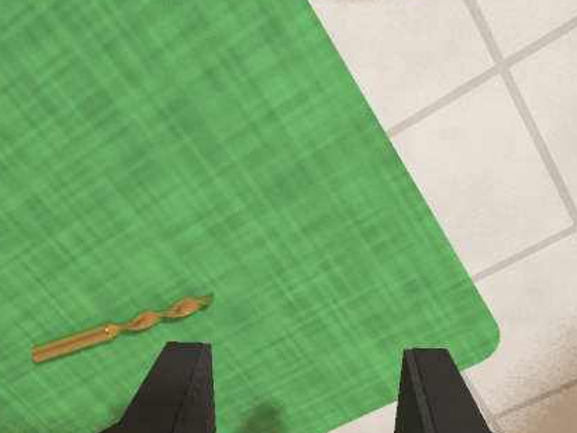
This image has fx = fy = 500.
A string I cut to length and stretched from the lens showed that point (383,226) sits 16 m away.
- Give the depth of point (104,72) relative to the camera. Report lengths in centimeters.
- It's roughly 14.3 centimeters from the lens.
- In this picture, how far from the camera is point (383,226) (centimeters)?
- Roughly 15.5 centimeters. The 16 m figure must have the wrong number or unit.
